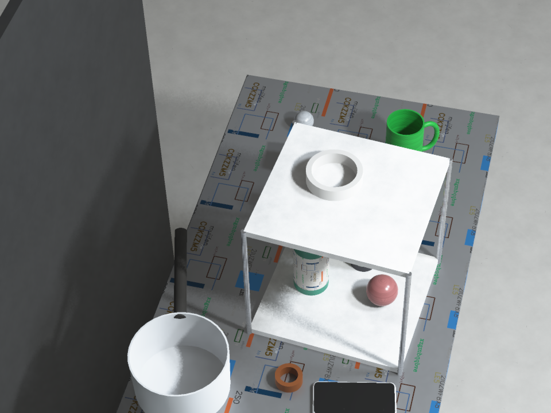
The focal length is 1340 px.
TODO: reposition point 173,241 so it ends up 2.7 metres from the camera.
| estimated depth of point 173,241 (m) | 3.5 |
